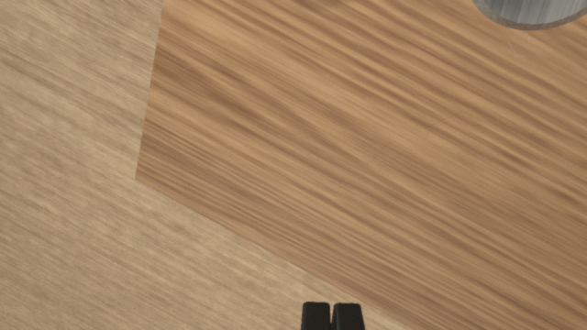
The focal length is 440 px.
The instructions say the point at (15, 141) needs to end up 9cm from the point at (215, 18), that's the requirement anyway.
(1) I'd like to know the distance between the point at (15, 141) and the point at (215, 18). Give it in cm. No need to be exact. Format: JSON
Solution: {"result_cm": 186}
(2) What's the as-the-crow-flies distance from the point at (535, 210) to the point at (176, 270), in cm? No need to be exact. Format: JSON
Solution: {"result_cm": 192}
